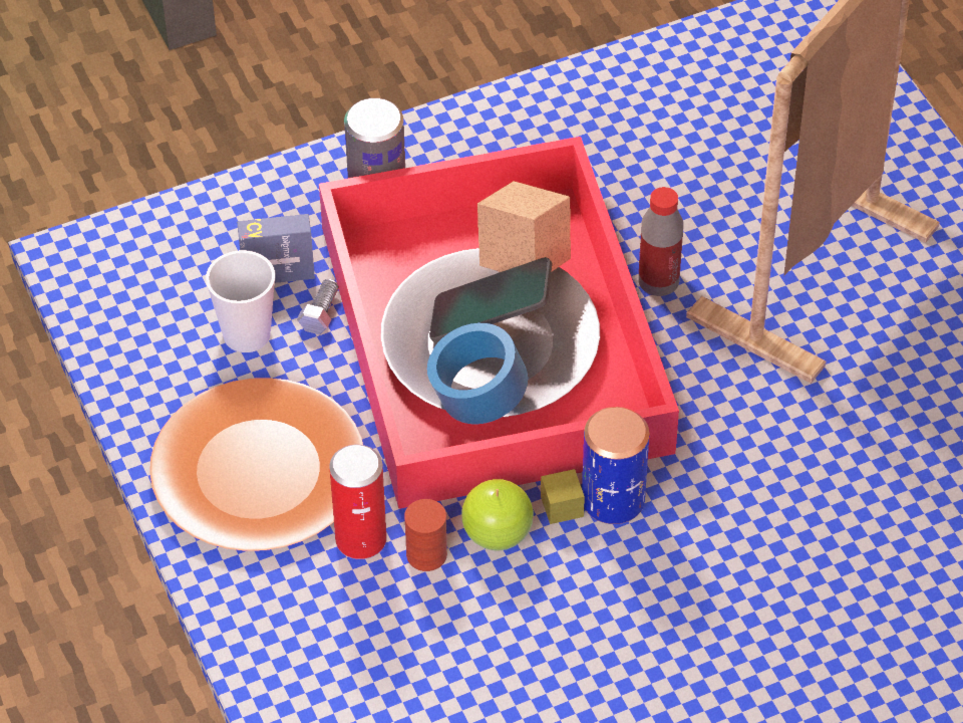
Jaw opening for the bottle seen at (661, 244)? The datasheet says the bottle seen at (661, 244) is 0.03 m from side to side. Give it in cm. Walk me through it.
Actual span ≈ 3.0 cm (as stated)
Answer: 3.0 cm
